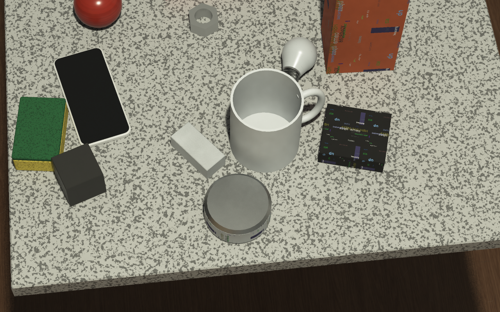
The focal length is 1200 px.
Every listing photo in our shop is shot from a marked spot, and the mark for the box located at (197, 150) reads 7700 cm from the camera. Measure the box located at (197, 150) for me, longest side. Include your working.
7700 cm can't be right, so I'll go by the picture.
Depth ~ 154.8 cm
Endpoints: (177, 131), (218, 169)
Size in pixels = sqrt((218 - 177)**2 + (169 - 131)**2) = 56 px
Real size = depth * size in pixels / focal length = 154.8 * 56 / 1200 = 7.2 cm
